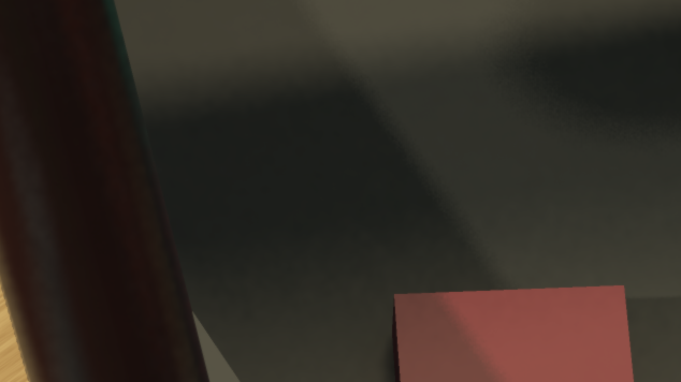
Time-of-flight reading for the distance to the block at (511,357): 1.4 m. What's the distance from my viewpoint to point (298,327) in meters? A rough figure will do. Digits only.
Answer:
1.4
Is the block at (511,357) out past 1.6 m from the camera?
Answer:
no
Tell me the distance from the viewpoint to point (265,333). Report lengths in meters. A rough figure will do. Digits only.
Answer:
1.4
